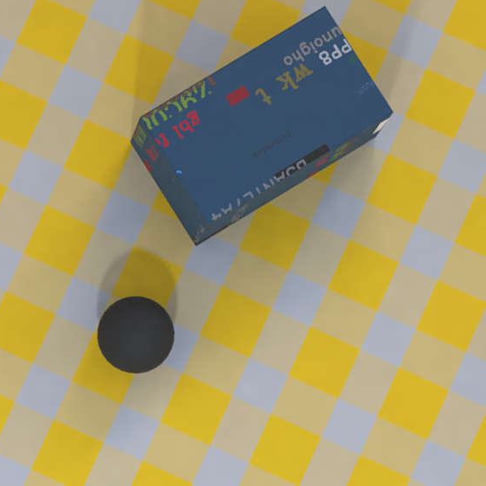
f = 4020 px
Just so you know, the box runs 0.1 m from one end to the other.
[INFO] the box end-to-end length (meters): 0.1
